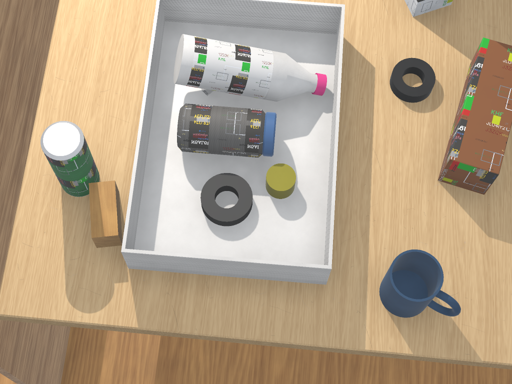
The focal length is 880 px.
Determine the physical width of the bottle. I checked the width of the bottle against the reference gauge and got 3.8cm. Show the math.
Actual size ≈ 3.8 cm (as stated)
Answer: 3.8 cm
